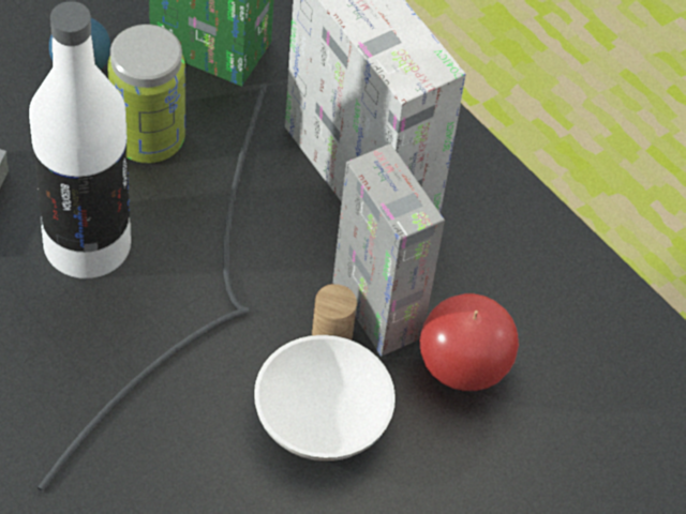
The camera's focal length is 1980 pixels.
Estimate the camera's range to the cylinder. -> 1.64 metres
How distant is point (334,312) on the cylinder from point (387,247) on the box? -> 0.1 metres
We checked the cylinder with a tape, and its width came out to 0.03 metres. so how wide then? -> 0.03 metres
